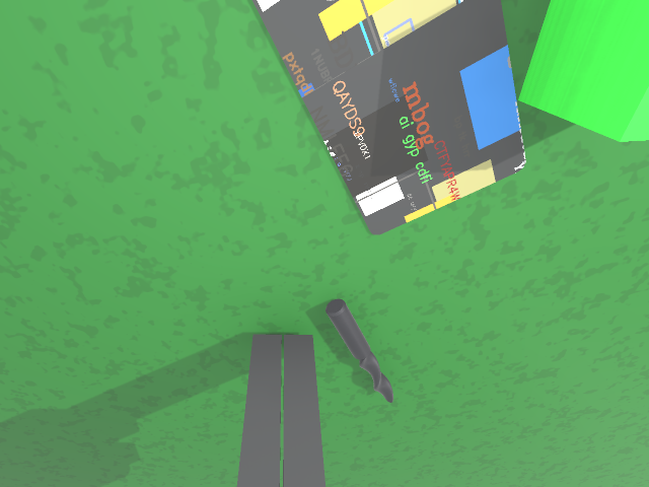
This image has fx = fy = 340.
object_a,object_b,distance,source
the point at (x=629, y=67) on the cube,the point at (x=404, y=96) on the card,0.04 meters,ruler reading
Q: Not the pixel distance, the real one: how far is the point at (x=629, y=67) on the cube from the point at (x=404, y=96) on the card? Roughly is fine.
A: 0.04 meters.
